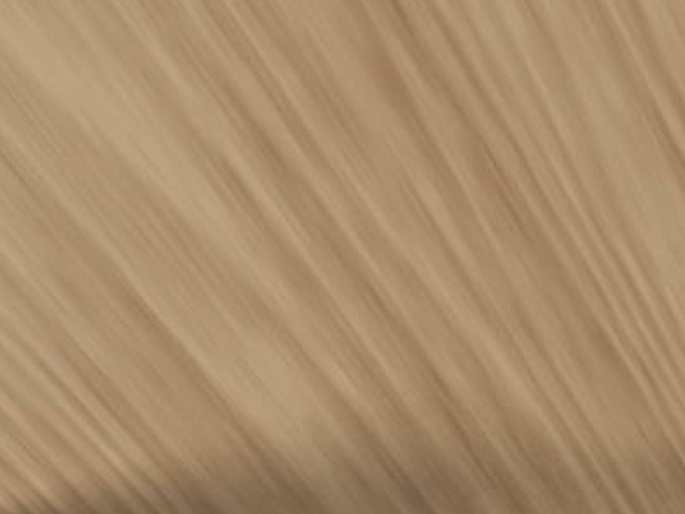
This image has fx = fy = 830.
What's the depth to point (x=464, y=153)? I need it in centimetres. Roughly 10.3 cm.
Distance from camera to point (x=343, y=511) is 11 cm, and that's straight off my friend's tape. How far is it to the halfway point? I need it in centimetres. It works out to 5.5 cm.
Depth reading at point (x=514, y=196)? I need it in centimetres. That's 9.7 cm.
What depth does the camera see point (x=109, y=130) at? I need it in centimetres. That's 9.3 cm.
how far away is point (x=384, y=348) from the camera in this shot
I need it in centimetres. It's 10.2 cm away.
